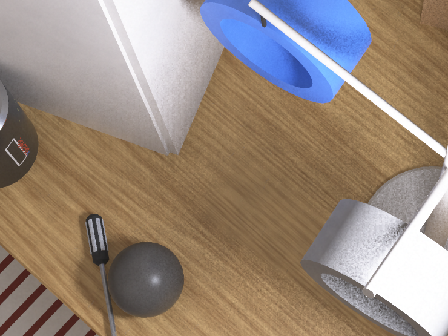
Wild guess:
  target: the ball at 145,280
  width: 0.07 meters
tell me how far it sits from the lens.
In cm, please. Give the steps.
True size ≈ 5.9 cm
Edges: (108, 280), (183, 280)
Apparent size = 183 − 108 = 75 px
Focal length ≈ 1270 px
Depth = focal length × true size ÷ apparent size = 1270 × 5.9 ÷ 75 = 99.9 cm
